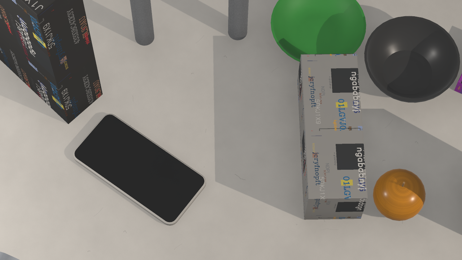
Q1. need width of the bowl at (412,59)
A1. 0.12 m

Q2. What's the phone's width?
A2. 0.08 m

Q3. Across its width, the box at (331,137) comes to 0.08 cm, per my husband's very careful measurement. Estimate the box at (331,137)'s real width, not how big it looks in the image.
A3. It looks closer to 0.08 m, so I'd double-check that 0.08 cm.

